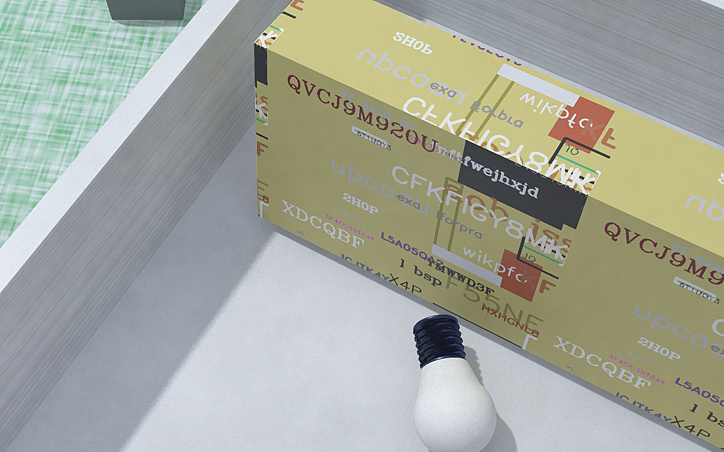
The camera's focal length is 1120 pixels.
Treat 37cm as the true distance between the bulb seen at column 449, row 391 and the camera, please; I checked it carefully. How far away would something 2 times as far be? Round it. 74cm
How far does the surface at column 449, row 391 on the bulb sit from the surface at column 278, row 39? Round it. 13cm
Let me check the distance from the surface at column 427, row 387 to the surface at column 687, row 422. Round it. 9cm
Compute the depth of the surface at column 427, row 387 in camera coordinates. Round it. 38cm
